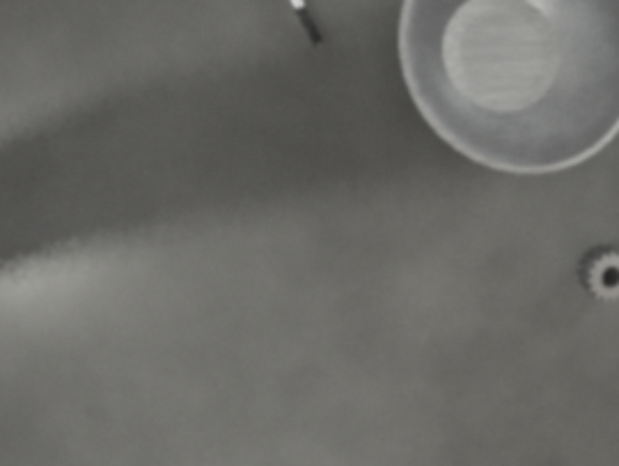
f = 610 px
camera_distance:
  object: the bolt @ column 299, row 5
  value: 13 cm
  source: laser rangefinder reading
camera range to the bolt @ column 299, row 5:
13 cm
